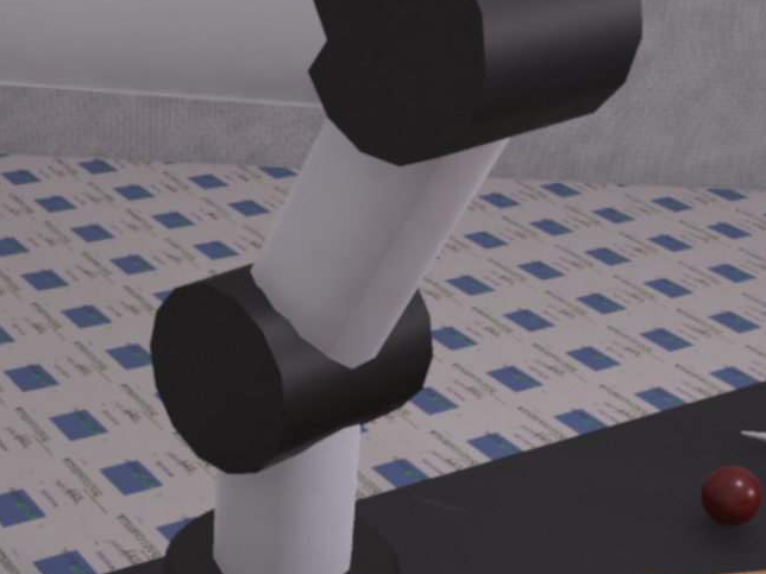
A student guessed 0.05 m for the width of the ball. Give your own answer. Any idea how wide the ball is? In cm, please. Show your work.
Distance ≈ 98.4 cm
Opposite edges: (710, 475), (752, 517)
Apparent size = √((752 − 710)² + (517 − 475)²) = 59 px
Focal length ≈ 1520 px
True size = distance × apparent size / focal length = 98.4 × 59 / 1520 = 3.8 cm
